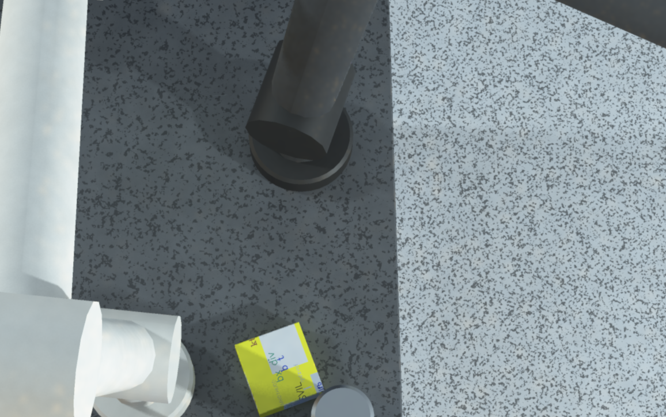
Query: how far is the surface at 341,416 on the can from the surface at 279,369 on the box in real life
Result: ~13 centimeters.
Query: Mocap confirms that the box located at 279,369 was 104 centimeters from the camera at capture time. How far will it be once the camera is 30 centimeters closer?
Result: 74 centimeters.
